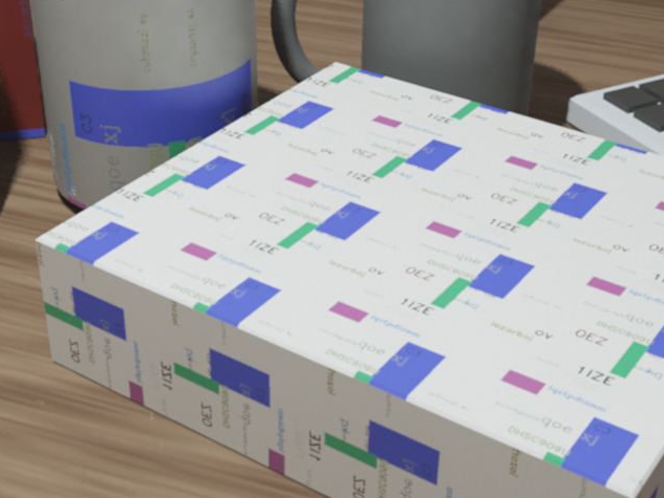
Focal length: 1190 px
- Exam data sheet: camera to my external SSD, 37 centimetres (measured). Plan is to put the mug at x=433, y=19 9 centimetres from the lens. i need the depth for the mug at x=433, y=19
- Approximately 44 centimetres
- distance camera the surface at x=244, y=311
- Approximately 31 centimetres
